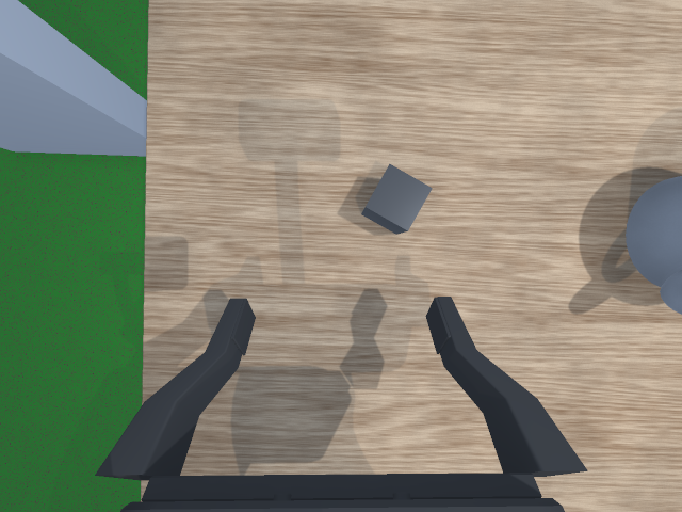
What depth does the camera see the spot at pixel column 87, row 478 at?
1039 mm
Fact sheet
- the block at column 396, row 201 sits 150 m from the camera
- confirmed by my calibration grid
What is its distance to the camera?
That 150 m doesn't fit this picture. I'd estimate 150 mm.
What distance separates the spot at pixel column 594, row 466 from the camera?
186 mm
